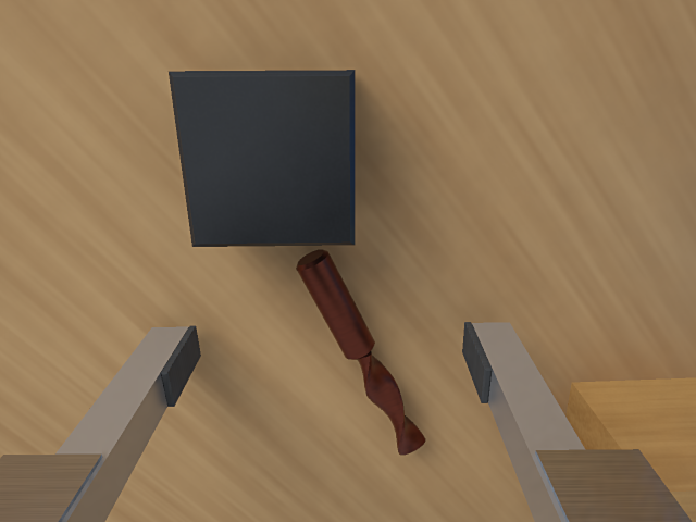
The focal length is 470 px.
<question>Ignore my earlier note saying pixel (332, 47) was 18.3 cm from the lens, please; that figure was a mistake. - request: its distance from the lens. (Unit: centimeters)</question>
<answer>13.4</answer>
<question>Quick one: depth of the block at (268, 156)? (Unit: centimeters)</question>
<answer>11.5</answer>
